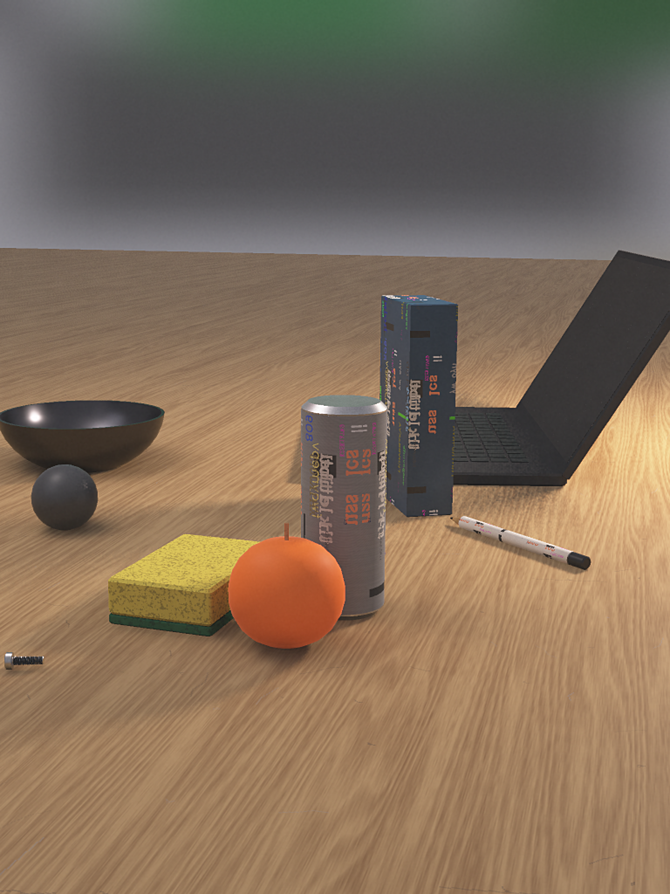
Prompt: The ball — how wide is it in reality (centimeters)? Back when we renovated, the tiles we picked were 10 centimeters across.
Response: Approximately 5 centimeters

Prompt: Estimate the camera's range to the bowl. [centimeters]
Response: Approximately 109 centimeters

